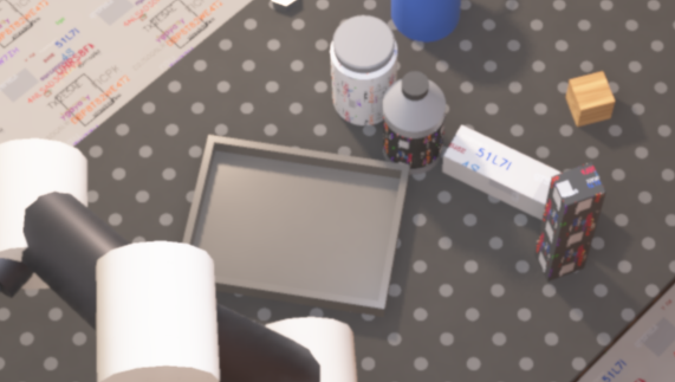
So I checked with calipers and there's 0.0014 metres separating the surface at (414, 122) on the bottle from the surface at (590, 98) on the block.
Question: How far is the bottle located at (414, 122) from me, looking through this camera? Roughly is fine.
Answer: about 1.8 metres

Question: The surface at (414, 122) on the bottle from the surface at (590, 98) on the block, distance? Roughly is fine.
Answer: I think there's been a mix-up: it looks like 0.2 metres, not 0.0014 metres.

